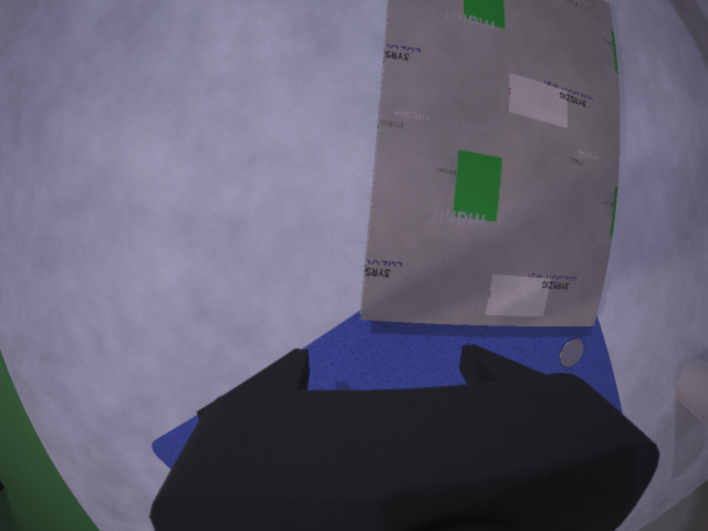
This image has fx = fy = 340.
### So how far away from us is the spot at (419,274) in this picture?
Somewhere near 17.5 cm.

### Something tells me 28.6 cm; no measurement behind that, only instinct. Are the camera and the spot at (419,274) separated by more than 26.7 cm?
no

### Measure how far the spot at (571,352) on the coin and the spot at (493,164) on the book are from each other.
Straight line: 14.1 cm.

